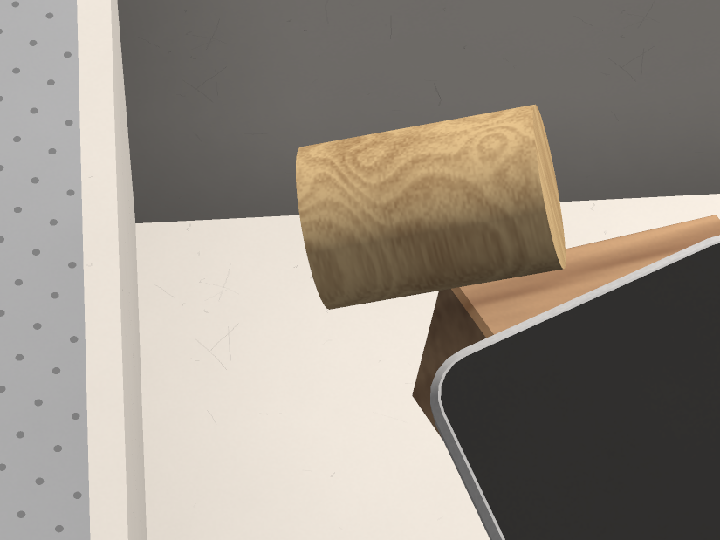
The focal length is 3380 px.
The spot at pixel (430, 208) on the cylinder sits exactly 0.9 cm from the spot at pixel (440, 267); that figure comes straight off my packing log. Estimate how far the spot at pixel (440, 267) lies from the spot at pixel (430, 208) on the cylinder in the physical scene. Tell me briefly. Straight line: 0.9 cm.
